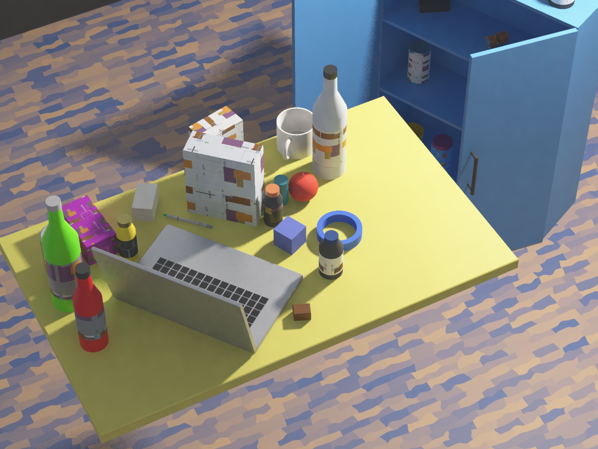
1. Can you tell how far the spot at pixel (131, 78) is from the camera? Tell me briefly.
The camera is 16.8 ft from the spot at pixel (131, 78).
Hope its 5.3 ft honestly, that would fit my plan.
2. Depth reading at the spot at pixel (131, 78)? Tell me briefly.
16.8 ft, roughly.
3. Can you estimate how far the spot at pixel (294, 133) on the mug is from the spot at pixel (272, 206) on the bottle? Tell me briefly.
That's roughly 1 ft.
